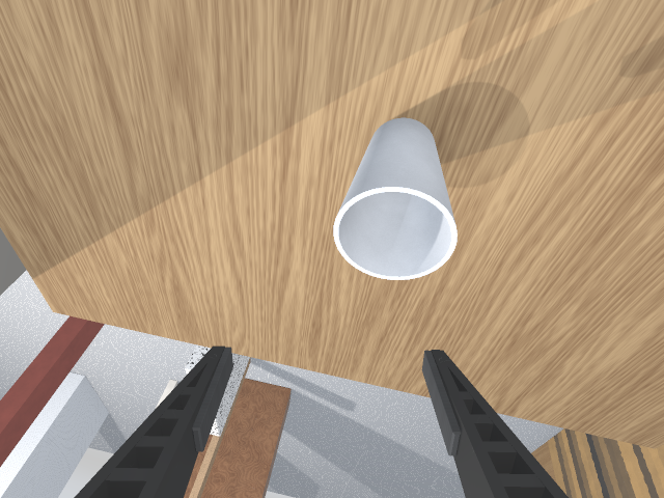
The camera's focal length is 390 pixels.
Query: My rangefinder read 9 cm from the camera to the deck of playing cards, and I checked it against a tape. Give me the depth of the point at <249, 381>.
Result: Around 240.1 cm
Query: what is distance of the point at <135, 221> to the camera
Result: Around 39.8 cm
